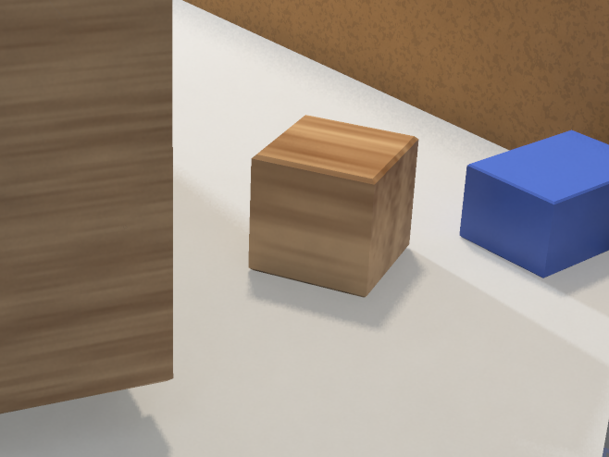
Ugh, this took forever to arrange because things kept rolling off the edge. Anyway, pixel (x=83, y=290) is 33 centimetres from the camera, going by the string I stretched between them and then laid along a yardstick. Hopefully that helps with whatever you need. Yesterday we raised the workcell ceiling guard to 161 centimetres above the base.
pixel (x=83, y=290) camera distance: 33 centimetres
